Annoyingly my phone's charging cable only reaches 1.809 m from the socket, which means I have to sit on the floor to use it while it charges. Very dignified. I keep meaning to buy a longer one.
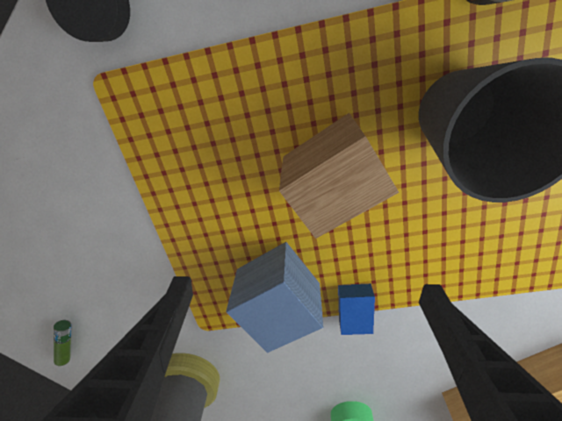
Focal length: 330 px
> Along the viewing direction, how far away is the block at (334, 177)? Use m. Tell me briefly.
The depth is 0.225 m.
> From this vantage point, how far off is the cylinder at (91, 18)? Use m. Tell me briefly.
I'd say 0.237 m.
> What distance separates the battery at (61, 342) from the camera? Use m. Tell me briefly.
Maybe 0.403 m.
